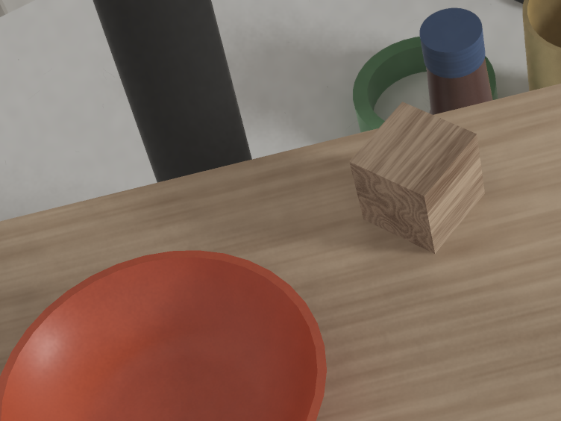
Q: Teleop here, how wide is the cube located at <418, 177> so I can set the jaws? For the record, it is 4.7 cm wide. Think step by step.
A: True span ≈ 4.7 cm, as given
There's nothing to calculate: the width is 4.7 cm.
